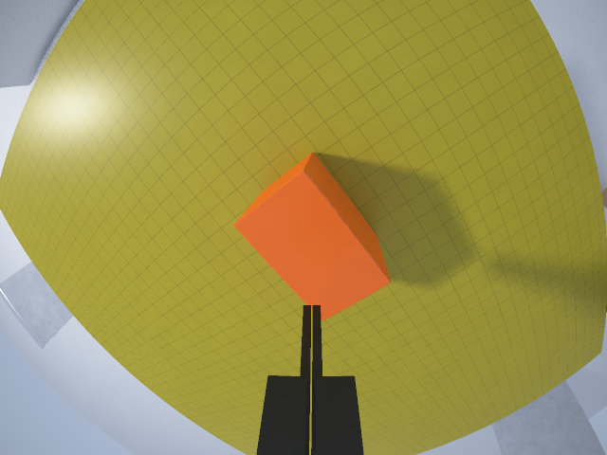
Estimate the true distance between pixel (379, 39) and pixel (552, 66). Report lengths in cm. Estimated: 16.4 cm.
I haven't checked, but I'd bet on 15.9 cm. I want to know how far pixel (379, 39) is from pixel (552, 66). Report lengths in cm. I'd say 16.4 cm.
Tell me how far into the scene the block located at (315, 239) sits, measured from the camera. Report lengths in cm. Estimated at 16.3 cm.
